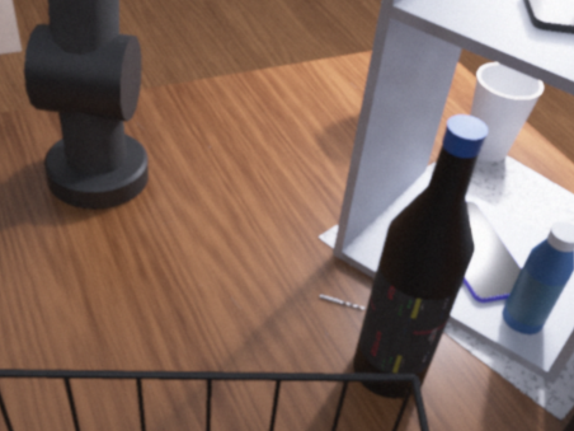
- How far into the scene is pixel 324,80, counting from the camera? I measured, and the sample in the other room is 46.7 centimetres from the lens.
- 112.3 centimetres.
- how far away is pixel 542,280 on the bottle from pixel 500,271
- 11 centimetres.
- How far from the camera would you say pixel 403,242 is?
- 57.9 centimetres.
